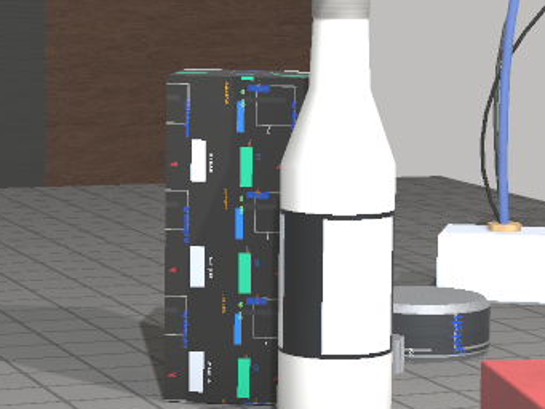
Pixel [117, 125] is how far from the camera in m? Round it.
5.3
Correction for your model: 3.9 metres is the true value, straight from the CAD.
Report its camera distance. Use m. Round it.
3.9
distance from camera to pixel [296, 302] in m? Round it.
0.9
